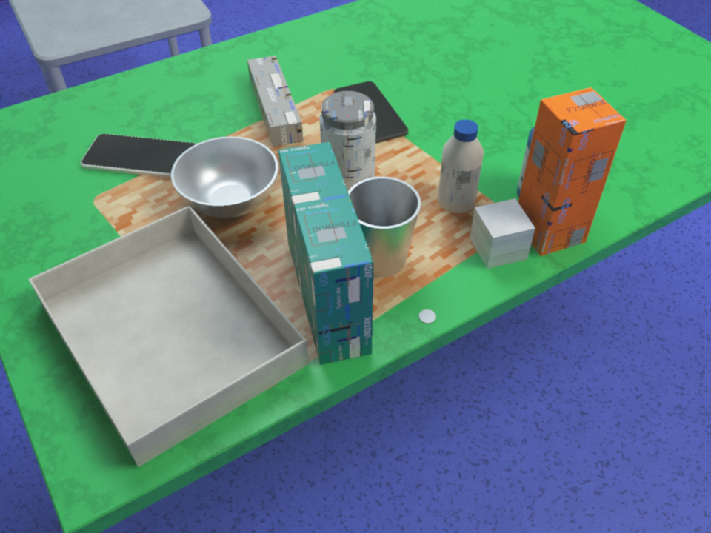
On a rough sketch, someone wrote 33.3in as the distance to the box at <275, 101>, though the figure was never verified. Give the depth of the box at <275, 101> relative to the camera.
Roughly 43in.
